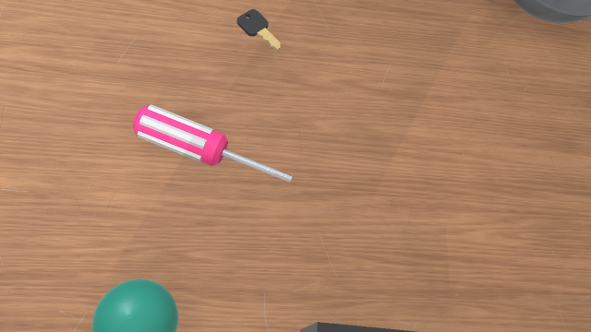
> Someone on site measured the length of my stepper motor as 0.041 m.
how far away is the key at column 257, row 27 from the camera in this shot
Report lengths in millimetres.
327
